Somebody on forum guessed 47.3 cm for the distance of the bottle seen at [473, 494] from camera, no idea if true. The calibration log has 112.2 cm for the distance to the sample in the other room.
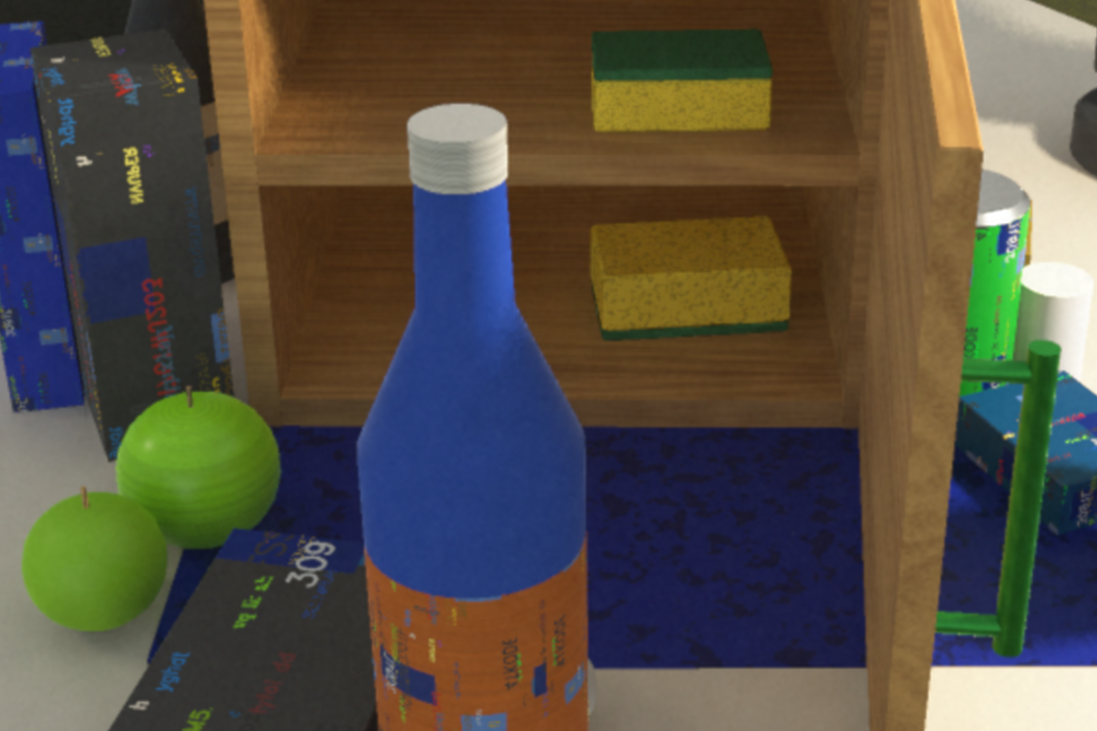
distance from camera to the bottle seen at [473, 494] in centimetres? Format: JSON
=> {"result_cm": 58.6}
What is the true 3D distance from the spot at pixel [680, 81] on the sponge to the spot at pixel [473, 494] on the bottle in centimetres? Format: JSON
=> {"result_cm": 37.5}
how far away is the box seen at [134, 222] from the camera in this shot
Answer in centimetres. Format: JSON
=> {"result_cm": 89.4}
